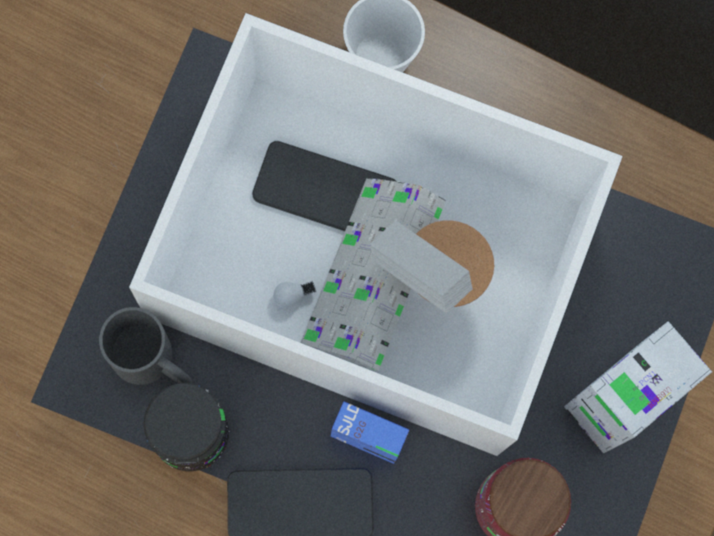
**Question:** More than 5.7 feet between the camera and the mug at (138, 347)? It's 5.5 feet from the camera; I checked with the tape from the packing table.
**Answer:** No

